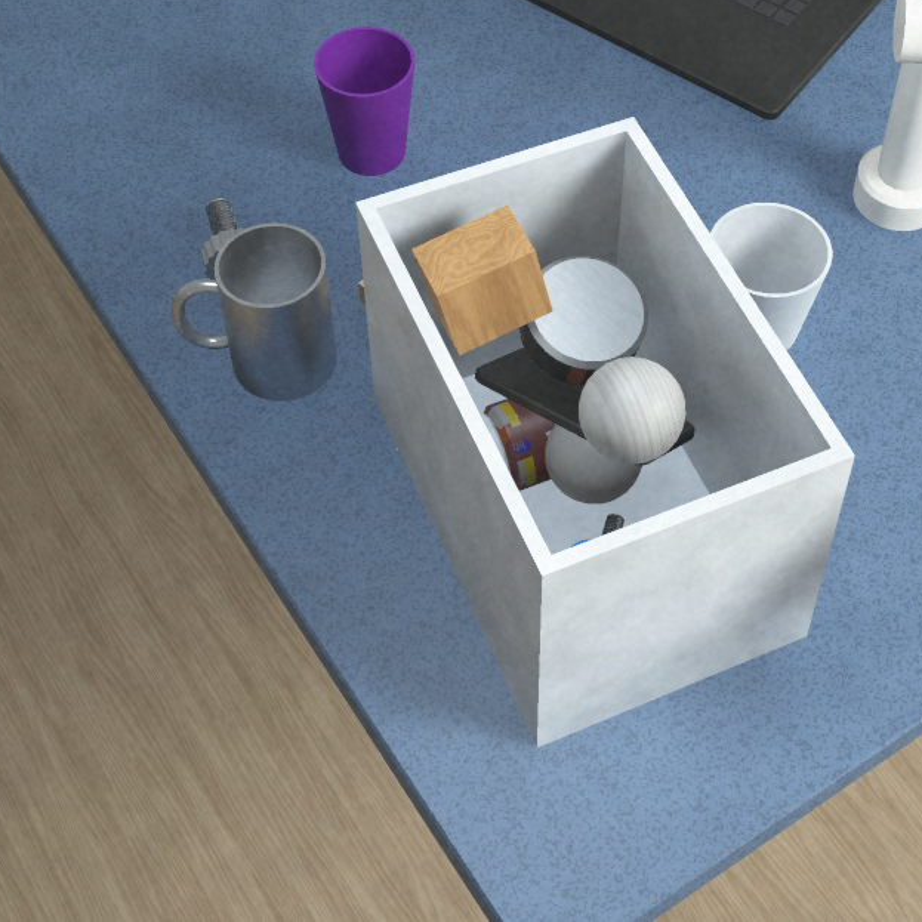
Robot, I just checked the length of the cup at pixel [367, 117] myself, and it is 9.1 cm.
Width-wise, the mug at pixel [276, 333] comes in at 9.1 cm.
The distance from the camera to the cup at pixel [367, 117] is 107.4 cm.
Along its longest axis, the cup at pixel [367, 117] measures 9.1 cm.
